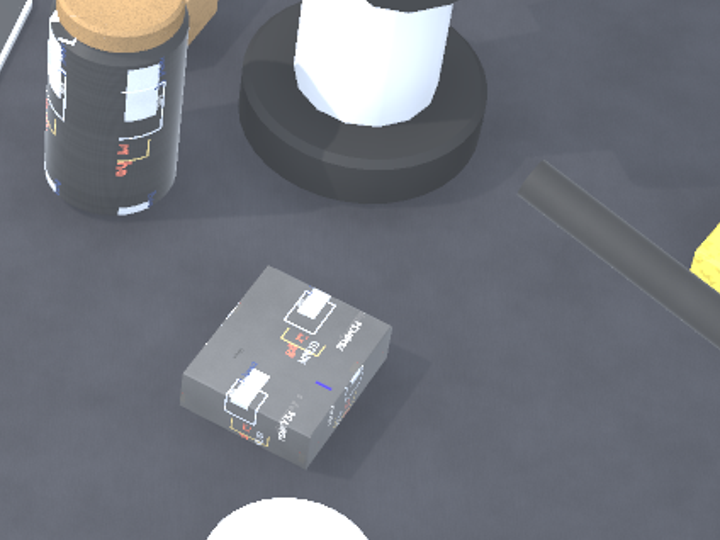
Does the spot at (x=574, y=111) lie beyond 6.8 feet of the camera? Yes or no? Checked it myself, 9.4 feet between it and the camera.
Yes.
